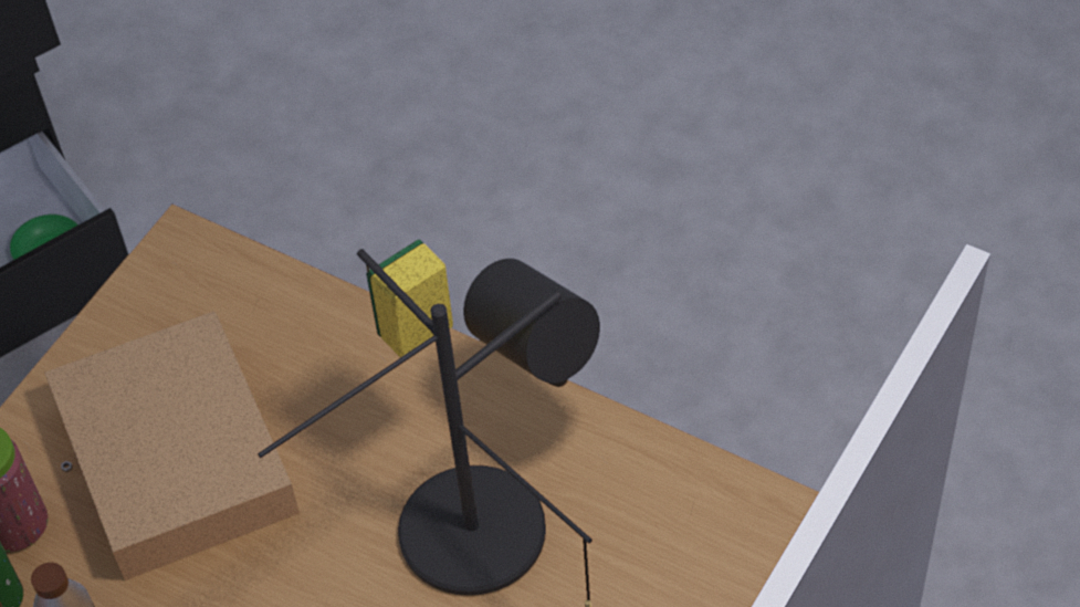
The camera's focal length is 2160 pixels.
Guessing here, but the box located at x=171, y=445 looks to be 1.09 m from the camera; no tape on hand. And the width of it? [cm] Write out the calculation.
Depth ~ 207.6 cm
Edge pixels: (84, 476), (258, 409)
Apparent size = sqrt((258 - 84)**2 + (476 - 409)**2) = 186 px
Actual size = depth * apparent size / focal length = 207.6 * 186 / 2160 = 17.9 cm
